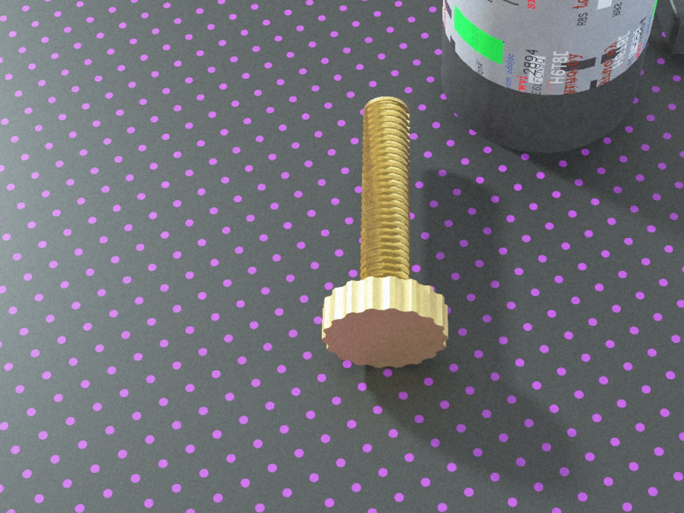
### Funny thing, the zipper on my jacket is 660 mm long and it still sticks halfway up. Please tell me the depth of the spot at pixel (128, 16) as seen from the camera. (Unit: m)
Maybe 0.636 metres.

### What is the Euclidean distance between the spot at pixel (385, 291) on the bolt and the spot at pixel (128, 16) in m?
They're about 0.222 metres apart.

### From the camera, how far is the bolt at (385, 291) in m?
Close to 0.496 metres.

